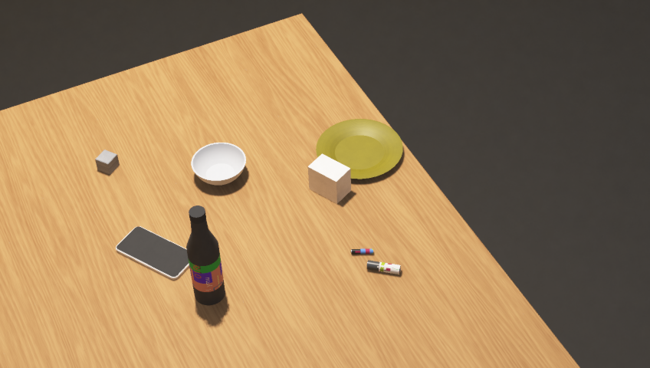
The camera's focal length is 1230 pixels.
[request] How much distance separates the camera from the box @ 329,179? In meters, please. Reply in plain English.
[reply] I'd estimate 2.49 m.
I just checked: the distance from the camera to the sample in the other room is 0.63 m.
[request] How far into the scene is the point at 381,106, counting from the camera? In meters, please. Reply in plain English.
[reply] Its depth is about 3.72 m.
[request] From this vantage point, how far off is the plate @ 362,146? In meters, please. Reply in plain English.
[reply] I'd estimate 2.64 m.
